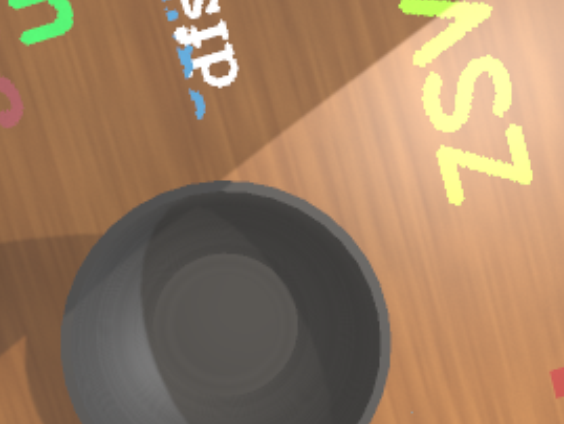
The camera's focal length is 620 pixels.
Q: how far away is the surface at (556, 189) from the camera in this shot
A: 0.227 meters
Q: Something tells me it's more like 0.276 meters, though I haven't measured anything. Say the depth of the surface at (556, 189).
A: 0.227 meters
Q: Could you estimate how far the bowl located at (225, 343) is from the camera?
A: 0.212 meters
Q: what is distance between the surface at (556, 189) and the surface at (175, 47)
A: 0.141 meters
